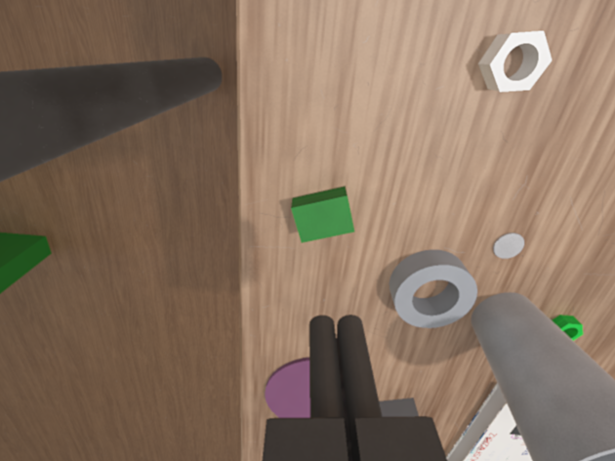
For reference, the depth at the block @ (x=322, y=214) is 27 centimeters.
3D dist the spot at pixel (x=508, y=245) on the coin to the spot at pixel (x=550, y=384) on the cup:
12 centimeters
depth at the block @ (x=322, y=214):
27 centimeters
